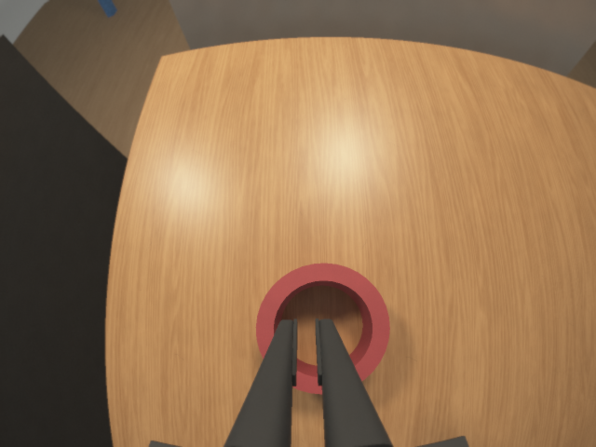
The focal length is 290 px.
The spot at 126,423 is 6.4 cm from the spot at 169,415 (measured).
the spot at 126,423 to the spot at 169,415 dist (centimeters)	6.4
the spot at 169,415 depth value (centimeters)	23.7
